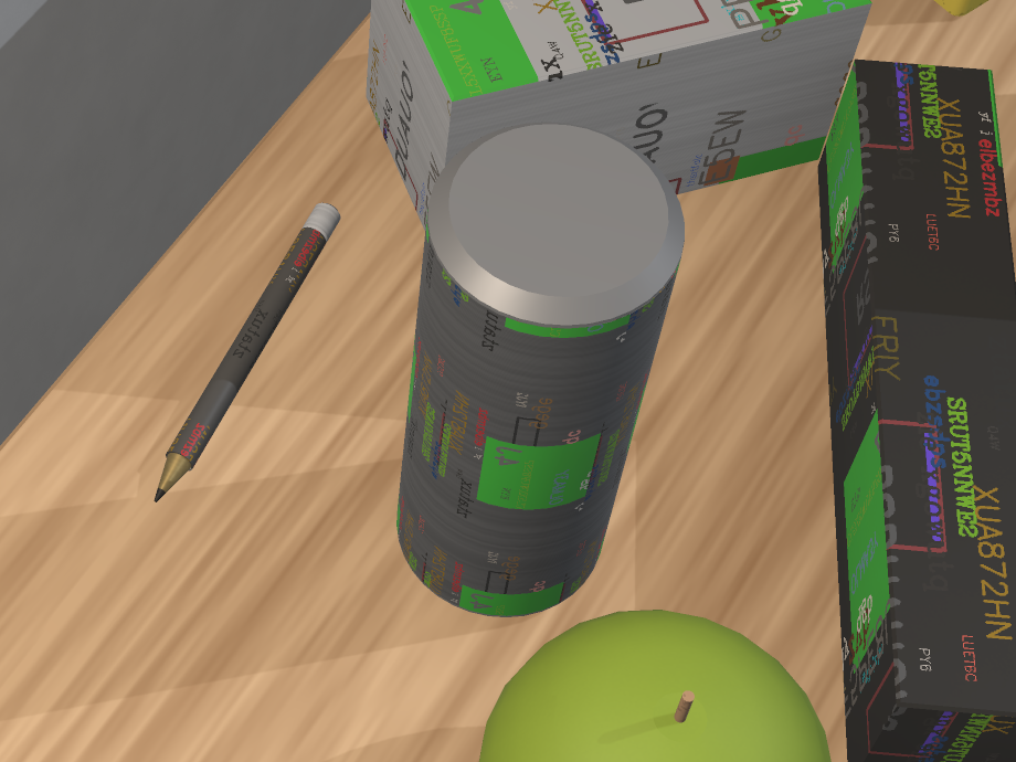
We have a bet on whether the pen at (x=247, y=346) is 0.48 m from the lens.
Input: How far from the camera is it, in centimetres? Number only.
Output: 56
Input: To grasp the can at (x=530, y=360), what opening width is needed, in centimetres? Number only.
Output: 5.1
